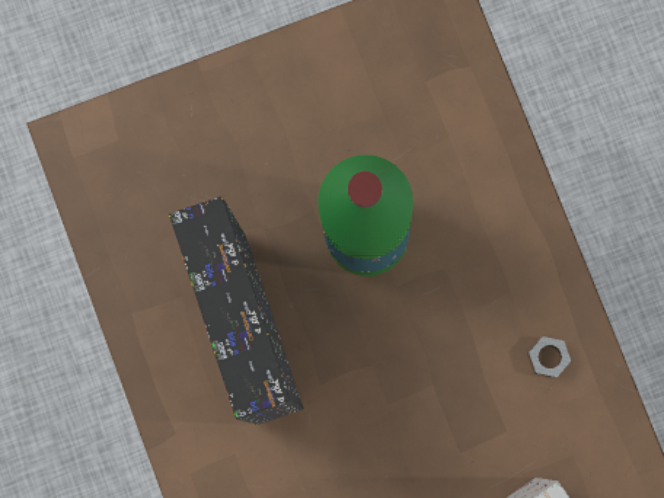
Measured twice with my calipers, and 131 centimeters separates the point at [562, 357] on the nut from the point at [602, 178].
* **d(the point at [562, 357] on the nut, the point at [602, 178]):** 131 centimeters
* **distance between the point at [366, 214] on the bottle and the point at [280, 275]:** 41 centimeters
